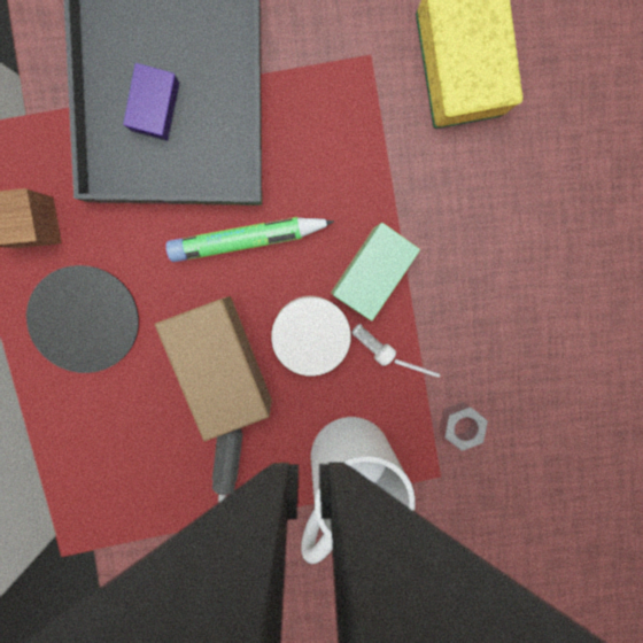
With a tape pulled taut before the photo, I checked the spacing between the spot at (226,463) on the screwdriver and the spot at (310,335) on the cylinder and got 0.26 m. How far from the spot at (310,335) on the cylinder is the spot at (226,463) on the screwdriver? 0.26 m
